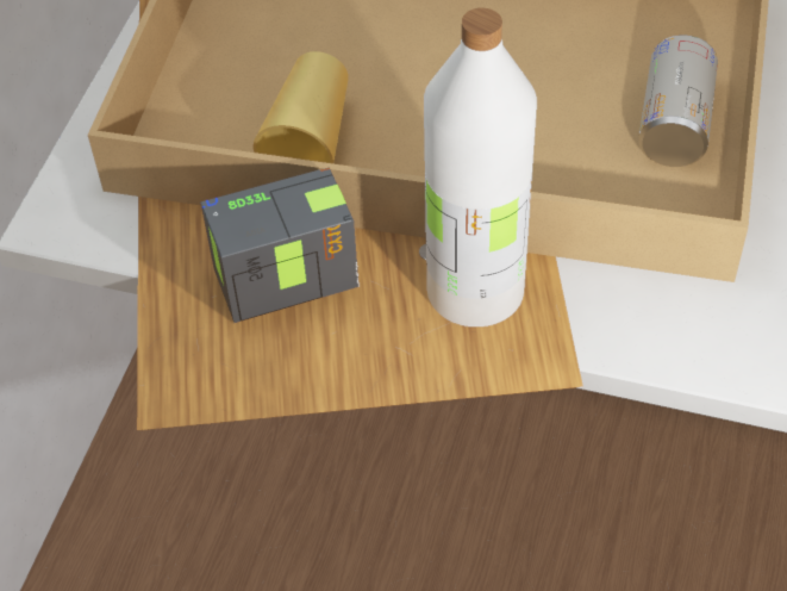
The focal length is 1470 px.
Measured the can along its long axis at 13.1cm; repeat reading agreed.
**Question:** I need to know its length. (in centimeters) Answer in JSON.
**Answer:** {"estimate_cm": 13.1}

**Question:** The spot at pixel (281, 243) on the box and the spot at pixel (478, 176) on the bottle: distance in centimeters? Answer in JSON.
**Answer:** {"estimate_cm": 19.6}

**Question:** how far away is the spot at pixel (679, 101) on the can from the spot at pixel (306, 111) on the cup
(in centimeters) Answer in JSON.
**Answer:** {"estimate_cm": 34.7}

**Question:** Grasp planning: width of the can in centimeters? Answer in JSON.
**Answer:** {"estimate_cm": 6.4}

